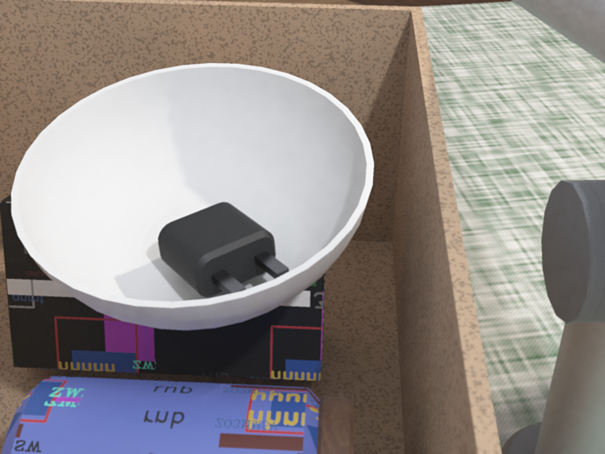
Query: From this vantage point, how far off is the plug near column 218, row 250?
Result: about 371 mm
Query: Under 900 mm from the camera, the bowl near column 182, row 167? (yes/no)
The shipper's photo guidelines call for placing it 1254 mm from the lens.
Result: yes
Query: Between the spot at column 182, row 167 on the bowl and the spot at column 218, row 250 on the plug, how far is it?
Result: about 90 mm
